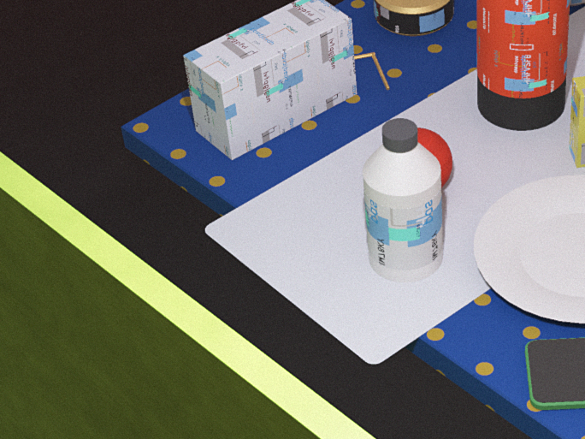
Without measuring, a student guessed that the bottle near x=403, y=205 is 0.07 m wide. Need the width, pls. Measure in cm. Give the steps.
Depth ≈ 135.7 cm
Edges: (364, 201), (440, 199)
Size in the image = √((440 − 364)² + (201 − 199)²) = 76 px
Focal length ≈ 1590 px
Physical size = depth × size in the image ÷ focal length = 135.7 × 76 ÷ 1590 = 6.5 cm
